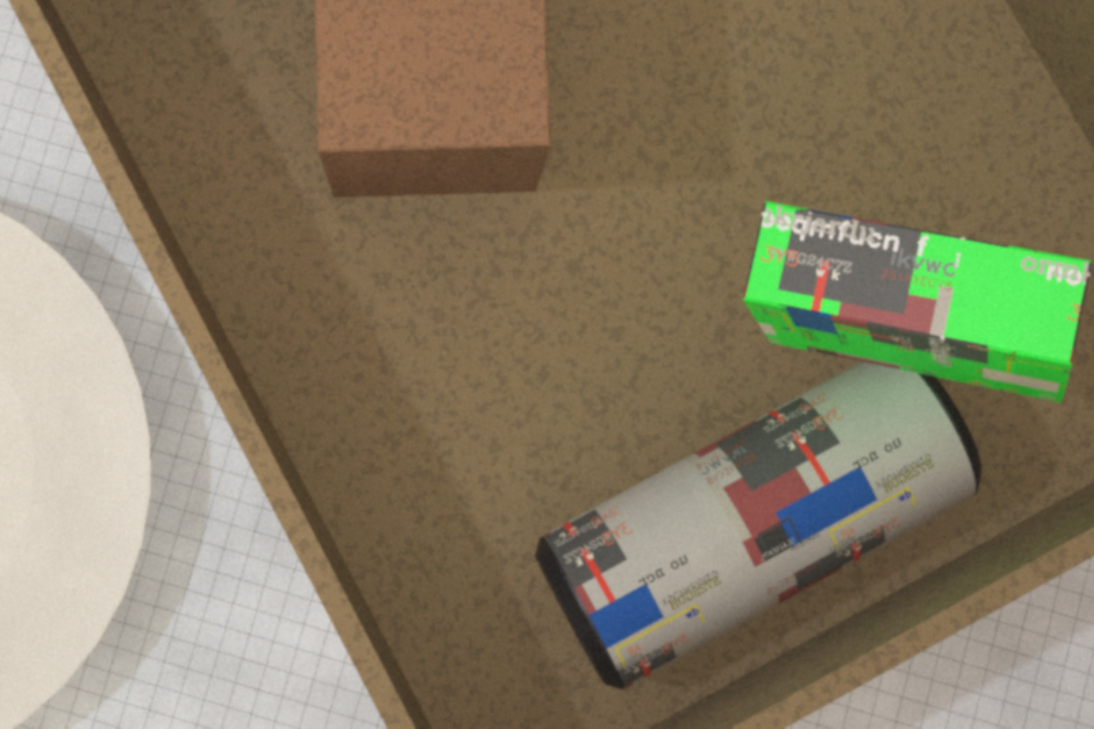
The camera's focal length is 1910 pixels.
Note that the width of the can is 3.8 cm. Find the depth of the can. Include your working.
True size = 3.8 cm (from the question)
Opposite edges: (721, 438), (803, 589)
Size in pixels = √((803 − 721)² + (589 − 438)²) = 172 px
Depth = focal length × true size ÷ size in pixels = 1910 × 3.8 ÷ 172 = 42.2 cm
